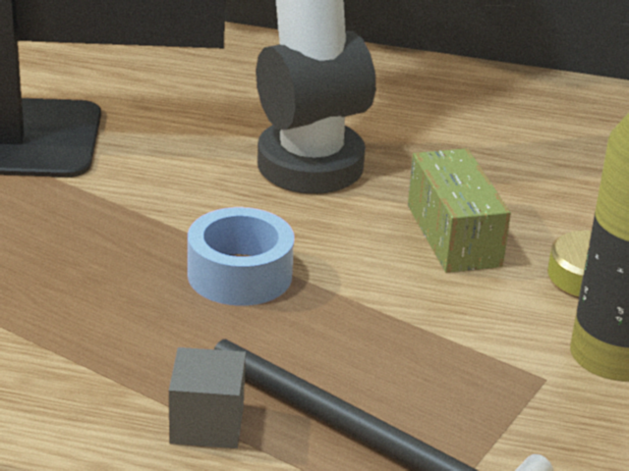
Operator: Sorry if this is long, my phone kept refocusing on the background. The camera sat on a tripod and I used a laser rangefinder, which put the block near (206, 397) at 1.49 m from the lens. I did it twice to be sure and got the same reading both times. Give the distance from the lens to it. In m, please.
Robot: 1.49
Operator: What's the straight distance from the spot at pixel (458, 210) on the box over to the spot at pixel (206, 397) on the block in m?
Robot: 0.46
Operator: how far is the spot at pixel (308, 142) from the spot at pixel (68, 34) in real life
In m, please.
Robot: 0.35
